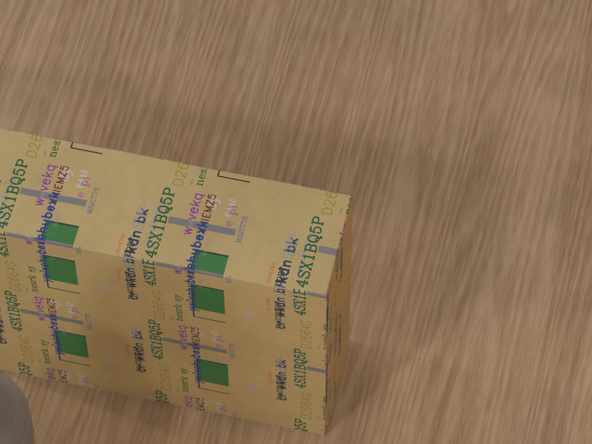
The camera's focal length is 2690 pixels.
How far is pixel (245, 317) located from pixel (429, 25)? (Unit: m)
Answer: 0.32 m
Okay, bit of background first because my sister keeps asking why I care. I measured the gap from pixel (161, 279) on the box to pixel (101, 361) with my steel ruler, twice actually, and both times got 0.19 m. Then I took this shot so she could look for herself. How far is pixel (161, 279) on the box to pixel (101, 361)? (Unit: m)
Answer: 0.19 m
